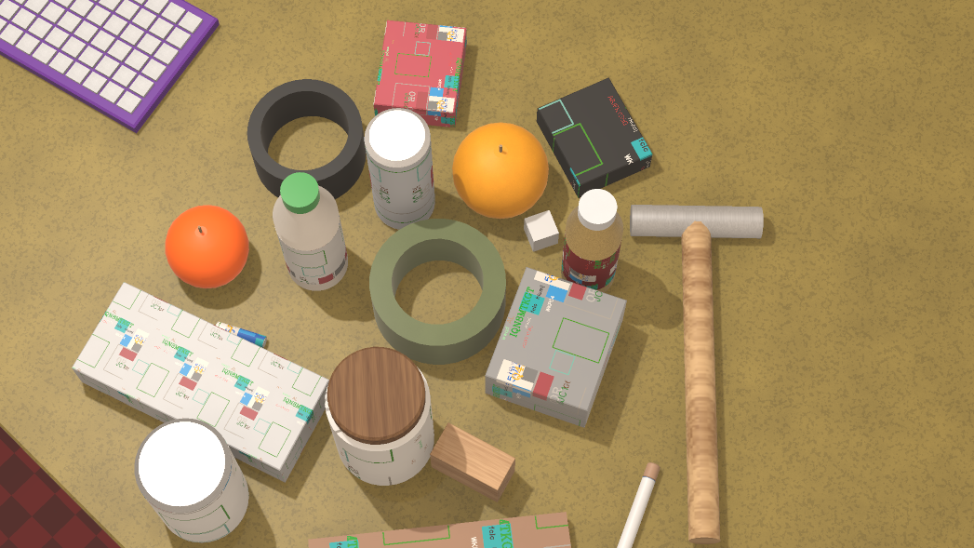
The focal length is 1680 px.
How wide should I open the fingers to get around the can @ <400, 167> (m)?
0.05
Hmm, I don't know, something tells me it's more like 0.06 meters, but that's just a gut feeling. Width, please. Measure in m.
0.05
